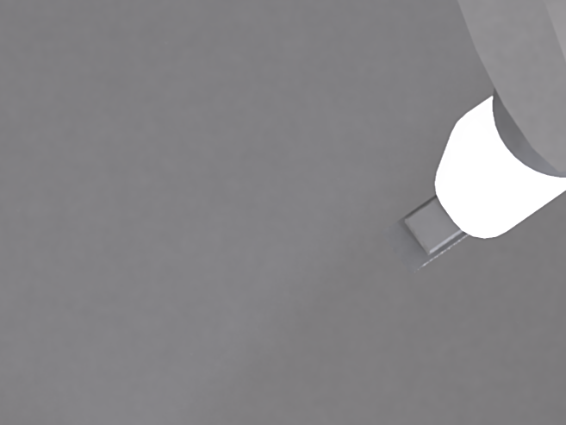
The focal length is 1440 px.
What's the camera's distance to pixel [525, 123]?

About 305 millimeters.

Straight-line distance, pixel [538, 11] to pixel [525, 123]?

About 47 millimeters, straight-line.

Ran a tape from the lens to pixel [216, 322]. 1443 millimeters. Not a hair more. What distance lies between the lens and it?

The depth is 1443 millimeters.

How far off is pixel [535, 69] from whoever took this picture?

The depth is 280 millimeters.

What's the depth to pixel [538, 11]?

Depth: 261 millimeters.

